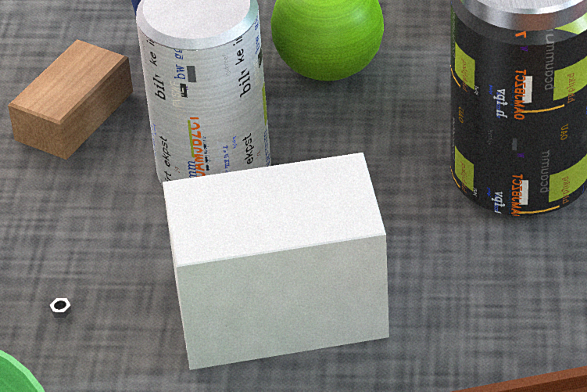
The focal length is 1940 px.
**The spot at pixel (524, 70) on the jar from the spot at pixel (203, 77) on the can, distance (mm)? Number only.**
172

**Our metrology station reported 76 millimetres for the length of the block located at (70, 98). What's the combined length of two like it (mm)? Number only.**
152

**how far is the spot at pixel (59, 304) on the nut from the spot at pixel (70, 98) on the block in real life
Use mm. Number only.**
141

